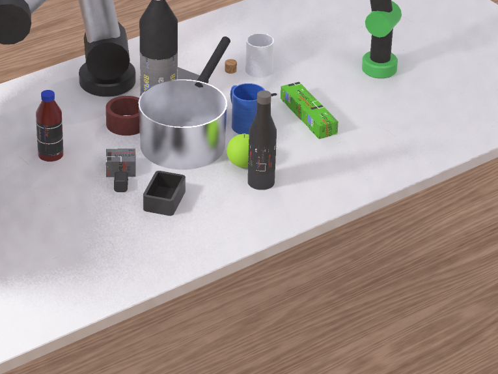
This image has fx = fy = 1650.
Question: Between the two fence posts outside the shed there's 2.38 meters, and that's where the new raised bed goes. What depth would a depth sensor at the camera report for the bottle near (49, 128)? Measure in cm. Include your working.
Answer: Actual size ≈ 5.6 cm
Endpoints: (37, 126), (62, 125)
Apparent size = sqrt((62 - 37)^2 + (126 - 125)^2) = 25 px
Distance = focal length * actual size / apparent size = 1650 * 5.6 / 25 = 369.6 cm
